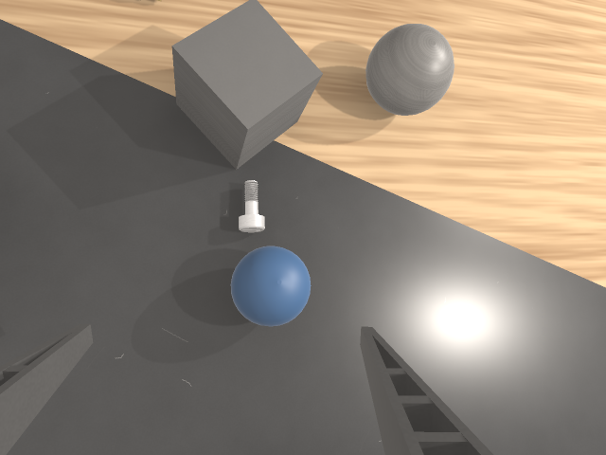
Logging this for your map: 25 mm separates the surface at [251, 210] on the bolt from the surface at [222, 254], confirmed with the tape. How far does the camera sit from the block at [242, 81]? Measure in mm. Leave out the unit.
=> 157
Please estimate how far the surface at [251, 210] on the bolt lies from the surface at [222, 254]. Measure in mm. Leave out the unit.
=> 25
